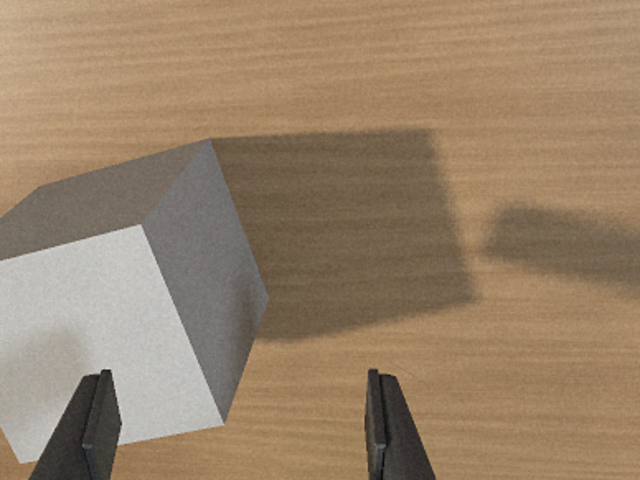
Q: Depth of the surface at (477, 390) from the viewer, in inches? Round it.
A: 8
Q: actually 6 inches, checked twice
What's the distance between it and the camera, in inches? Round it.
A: 6
